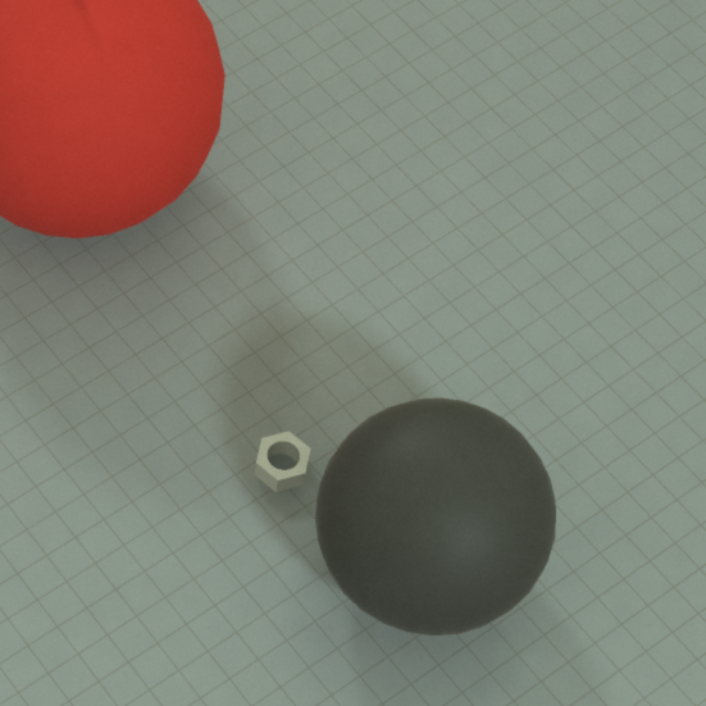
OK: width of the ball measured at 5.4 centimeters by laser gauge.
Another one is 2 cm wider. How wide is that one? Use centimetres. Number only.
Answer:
7.4
